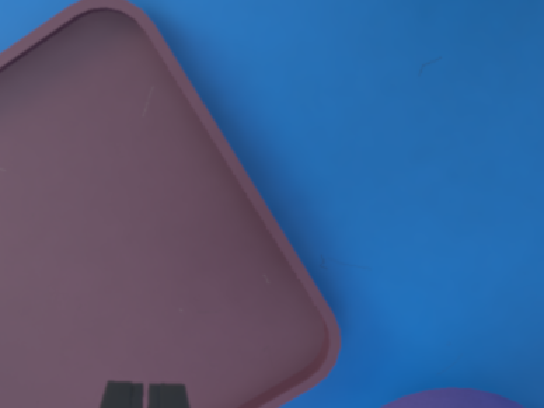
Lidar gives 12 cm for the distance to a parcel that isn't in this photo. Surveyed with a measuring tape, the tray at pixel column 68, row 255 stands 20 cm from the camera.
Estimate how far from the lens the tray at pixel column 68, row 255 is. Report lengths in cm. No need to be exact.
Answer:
20 cm
